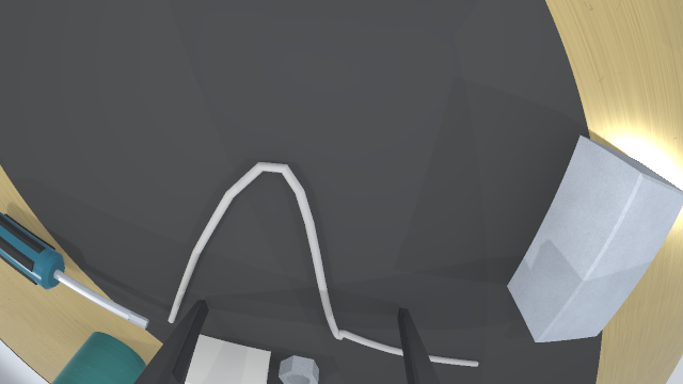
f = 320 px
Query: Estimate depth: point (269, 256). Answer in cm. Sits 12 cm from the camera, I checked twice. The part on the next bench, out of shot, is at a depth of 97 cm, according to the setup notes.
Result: 12 centimeters
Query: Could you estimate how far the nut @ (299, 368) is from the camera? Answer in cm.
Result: 14.5 centimeters
